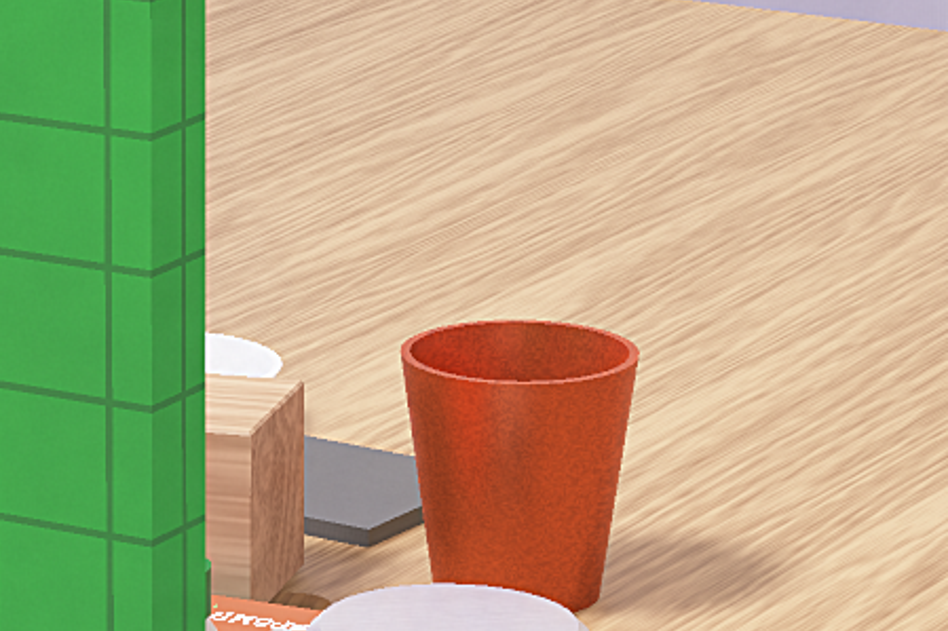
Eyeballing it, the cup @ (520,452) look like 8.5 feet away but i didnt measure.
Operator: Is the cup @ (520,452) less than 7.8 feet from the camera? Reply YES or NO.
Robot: YES.
